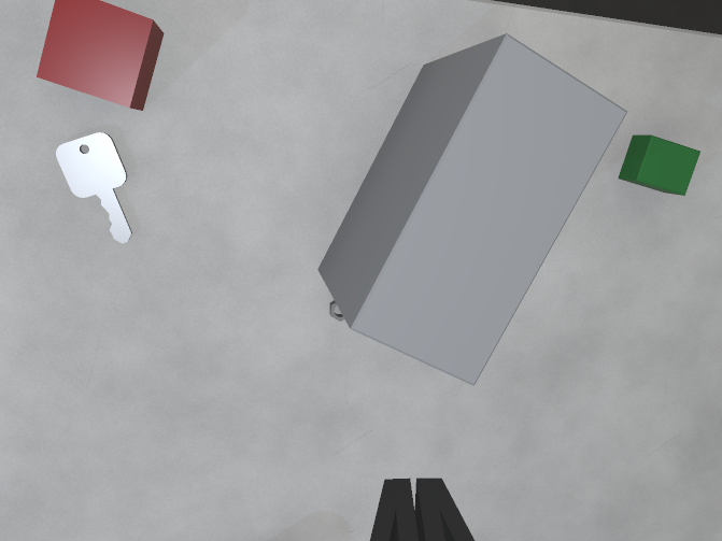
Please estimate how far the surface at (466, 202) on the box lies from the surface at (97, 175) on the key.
I'd say 164 millimeters.
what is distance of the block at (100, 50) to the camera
The camera is 237 millimeters from the block at (100, 50).
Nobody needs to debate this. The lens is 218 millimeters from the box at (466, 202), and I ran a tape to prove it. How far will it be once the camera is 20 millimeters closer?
That comes to 198 millimeters.
